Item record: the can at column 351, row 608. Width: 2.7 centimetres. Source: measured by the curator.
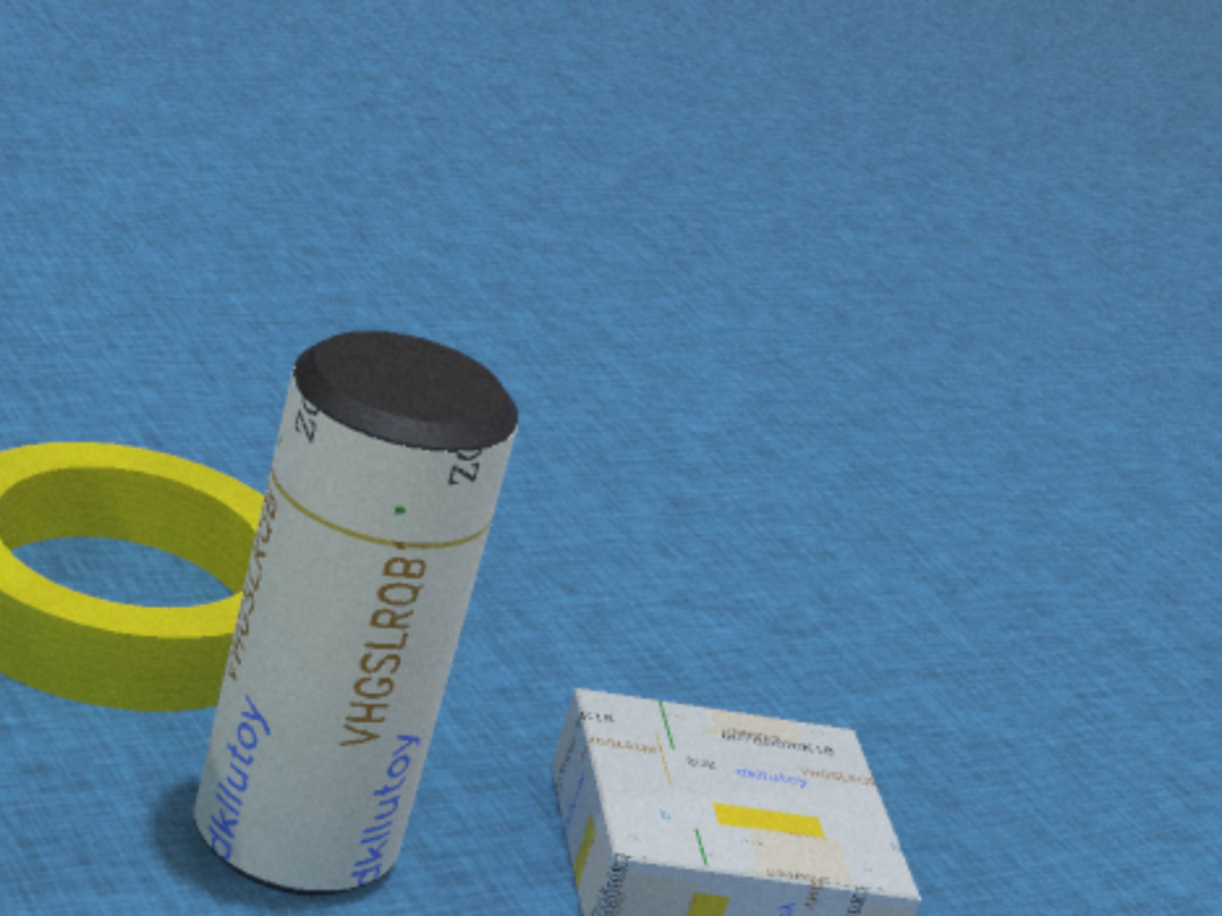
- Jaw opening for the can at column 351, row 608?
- 2.7 centimetres
